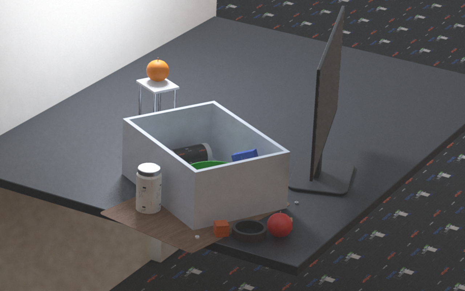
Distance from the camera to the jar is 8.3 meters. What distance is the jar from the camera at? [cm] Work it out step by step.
Distance from the camera ≈ 830.0 cm (given)
There's nothing to calculate: the depth is 830.0 cm.
